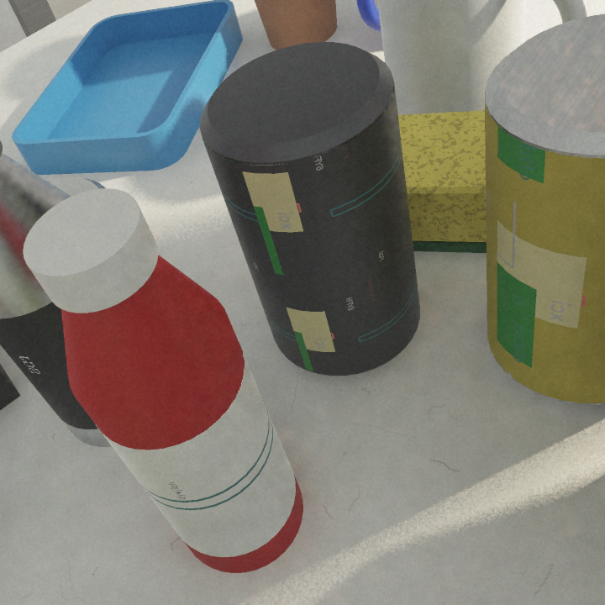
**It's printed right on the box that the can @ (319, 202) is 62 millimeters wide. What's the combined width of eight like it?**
496 millimeters

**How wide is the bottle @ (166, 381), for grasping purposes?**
approximately 46 millimeters

